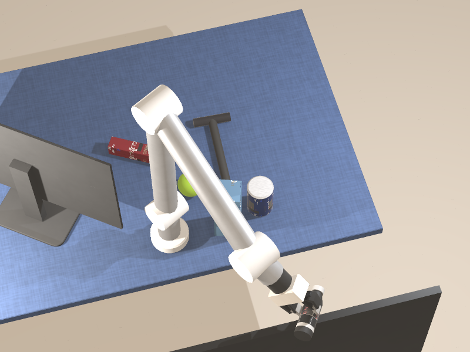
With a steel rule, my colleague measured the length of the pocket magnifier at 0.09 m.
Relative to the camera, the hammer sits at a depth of 3.39 m.
